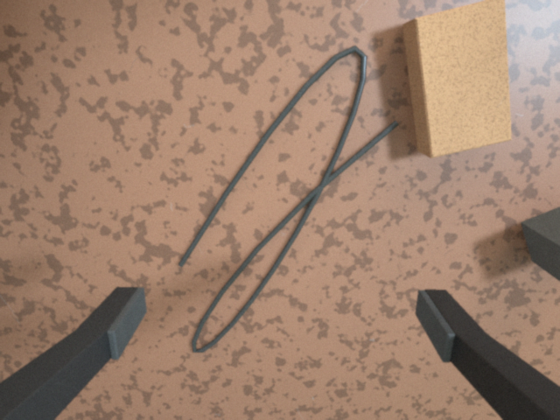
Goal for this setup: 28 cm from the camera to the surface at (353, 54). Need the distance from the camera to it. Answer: Looks like 21.1 cm.
